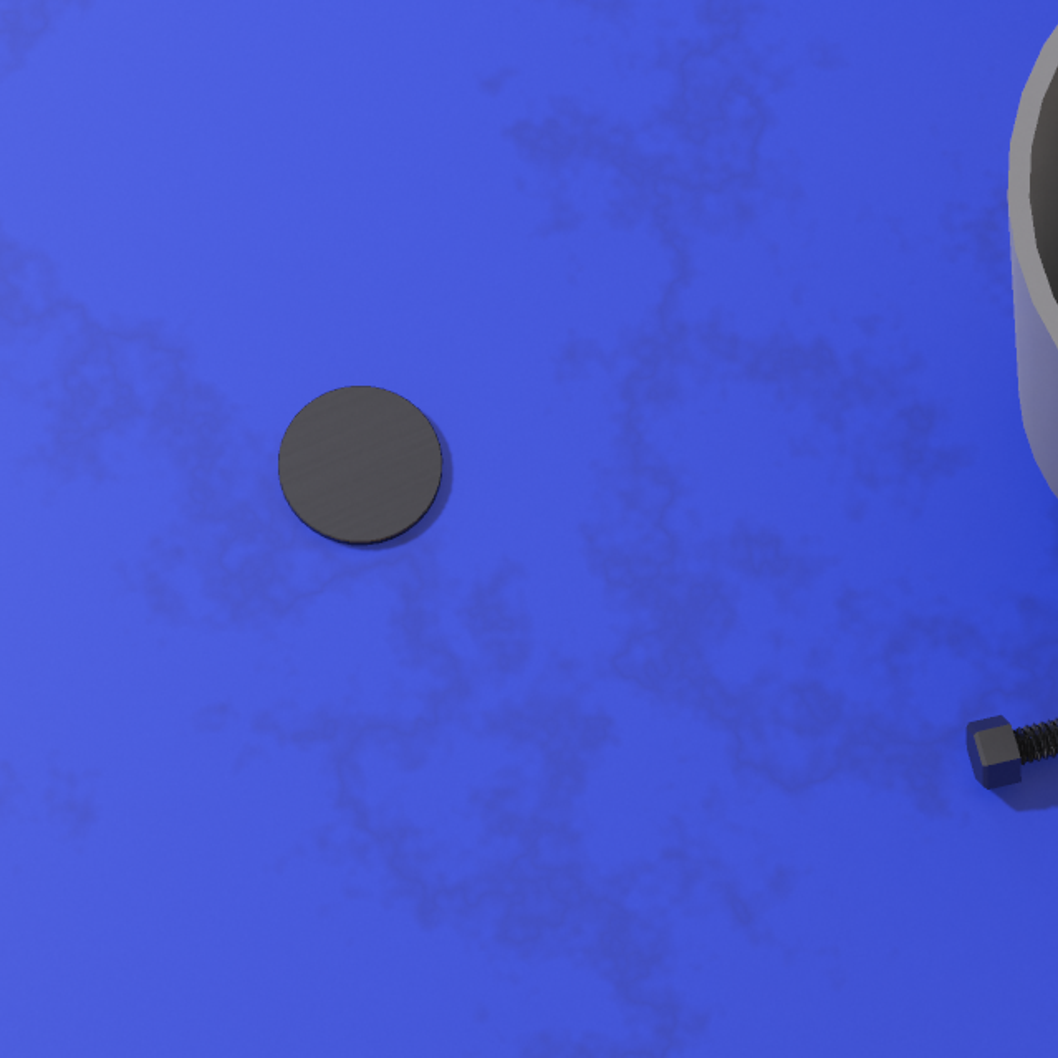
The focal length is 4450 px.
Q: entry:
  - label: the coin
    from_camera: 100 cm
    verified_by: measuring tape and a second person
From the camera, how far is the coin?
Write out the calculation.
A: Distance from the camera = 100.0 cm (your figure)
Answer: 100.0 cm
